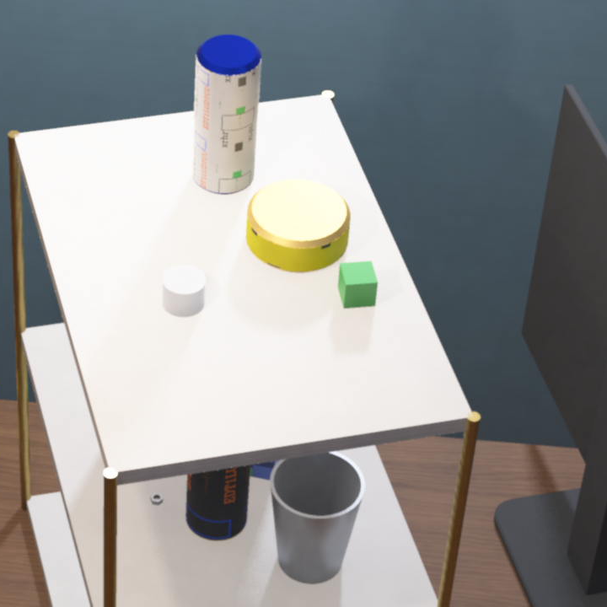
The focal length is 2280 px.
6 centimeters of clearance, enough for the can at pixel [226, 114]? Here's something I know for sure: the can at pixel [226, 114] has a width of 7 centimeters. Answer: No
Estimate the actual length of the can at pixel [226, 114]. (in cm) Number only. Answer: 19
